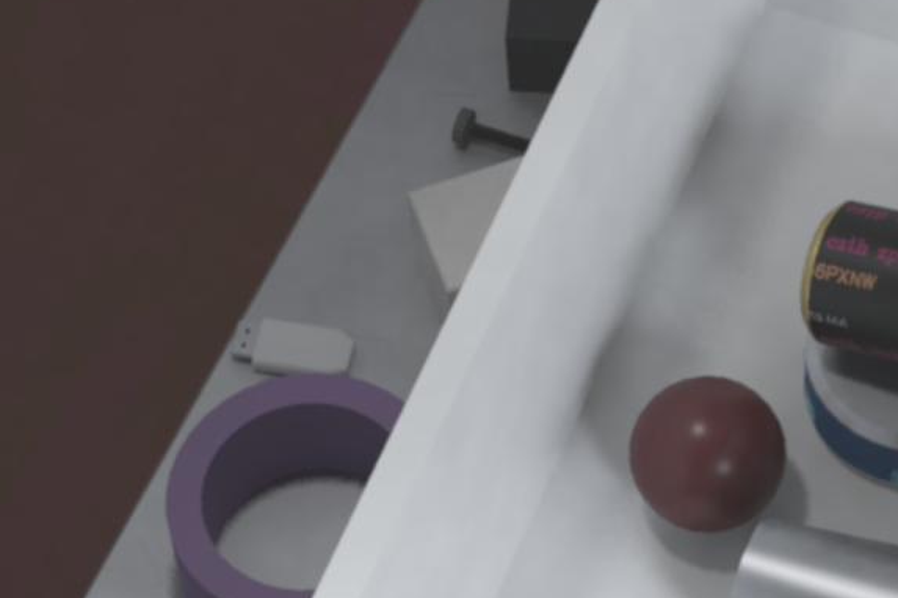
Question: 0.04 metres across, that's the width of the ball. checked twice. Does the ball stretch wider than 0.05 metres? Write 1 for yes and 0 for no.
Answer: 0

